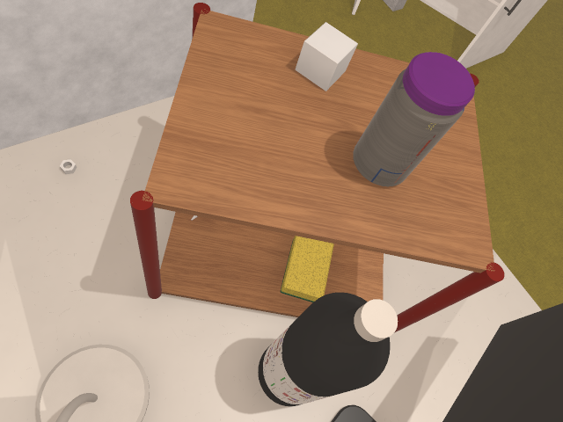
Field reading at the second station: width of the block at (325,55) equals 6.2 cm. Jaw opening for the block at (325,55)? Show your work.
Actual size = 6.2 cm (given)
There's nothing to calculate: the width is 6.2 cm.
